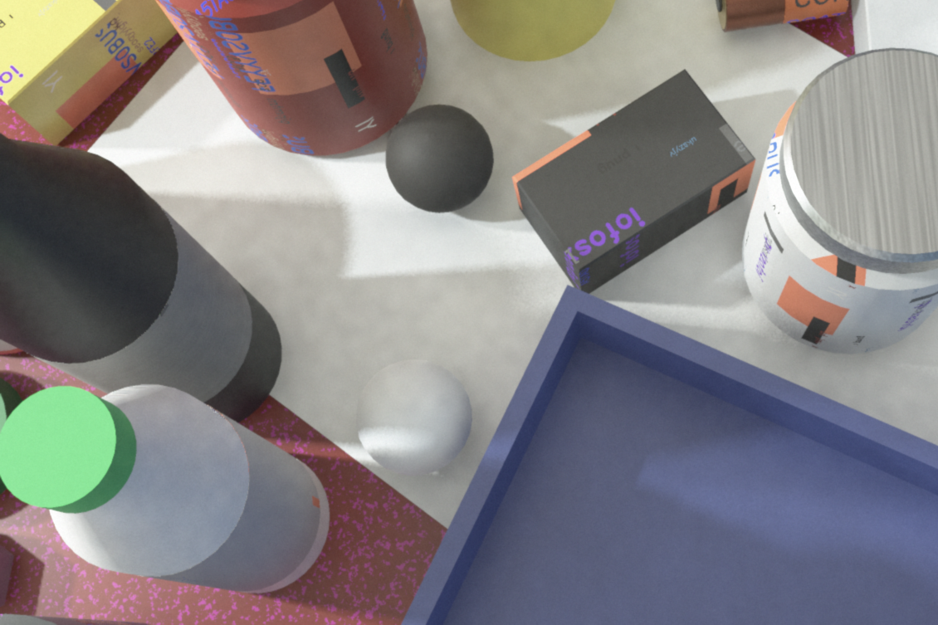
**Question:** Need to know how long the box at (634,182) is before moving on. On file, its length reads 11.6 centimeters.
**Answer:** 11.6 centimeters

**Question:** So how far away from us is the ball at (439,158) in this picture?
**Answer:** 61.7 centimeters

